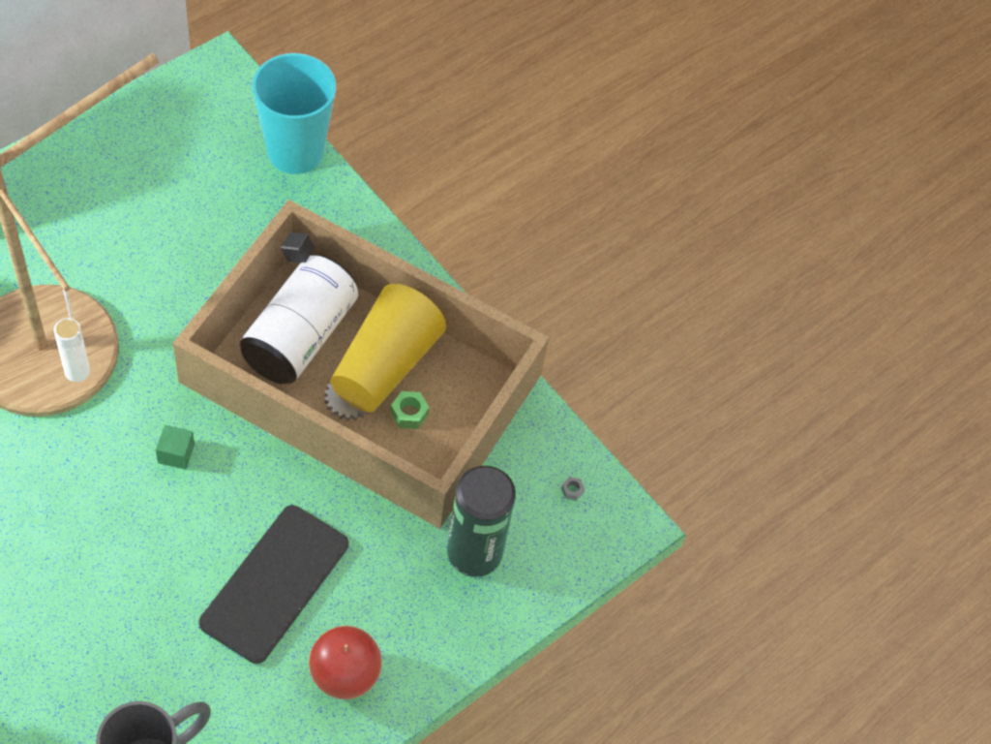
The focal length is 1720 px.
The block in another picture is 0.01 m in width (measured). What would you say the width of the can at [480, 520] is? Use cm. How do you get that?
Distance from the camera ≈ 152.7 cm
Edge pixels: (452, 515), (508, 527)
Size in the image = √((508 − 452)² + (527 − 515)²) = 57 px
Actual size = distance from the camera × size in the image ÷ focal length = 152.7 × 57 ÷ 1720 = 5.1 cm
